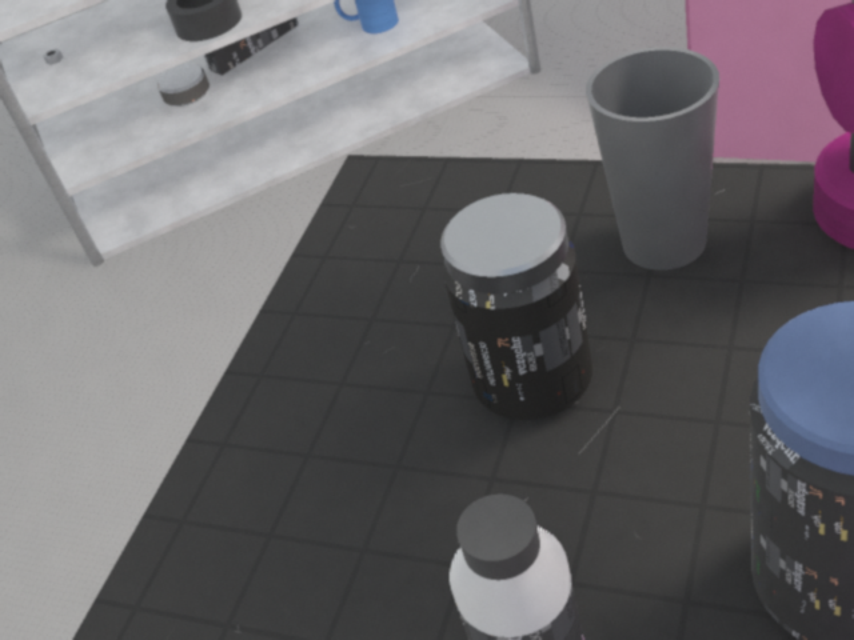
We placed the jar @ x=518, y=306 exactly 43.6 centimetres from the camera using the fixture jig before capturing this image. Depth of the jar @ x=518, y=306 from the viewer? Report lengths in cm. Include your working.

Depth = 43.6 cm, as given
Answer: 43.6 cm
